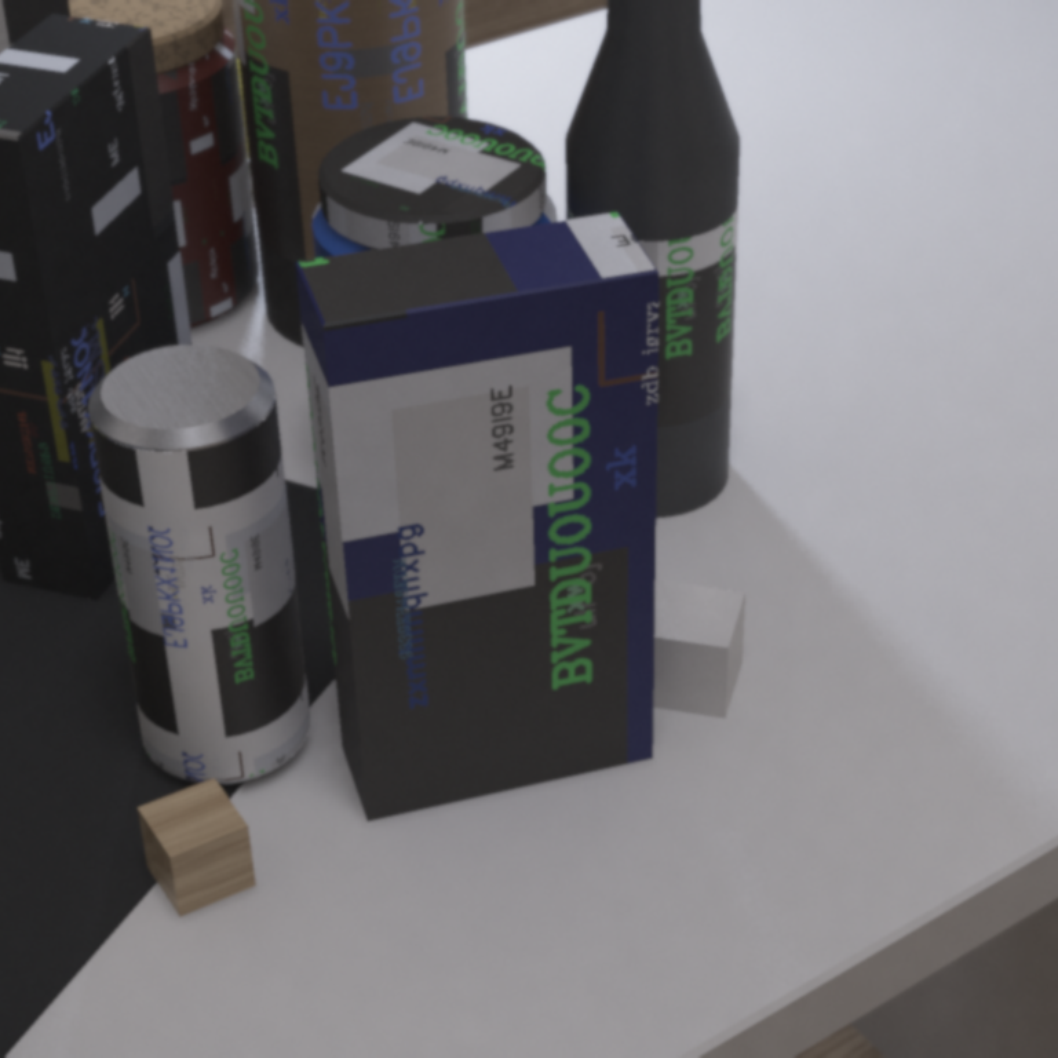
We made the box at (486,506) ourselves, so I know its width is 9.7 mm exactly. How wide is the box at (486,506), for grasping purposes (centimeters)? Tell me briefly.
That 9.7 mm doesn't fit this picture. I'd estimate 9.7 cm.
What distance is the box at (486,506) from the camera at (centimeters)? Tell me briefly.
That's 64.3 cm.
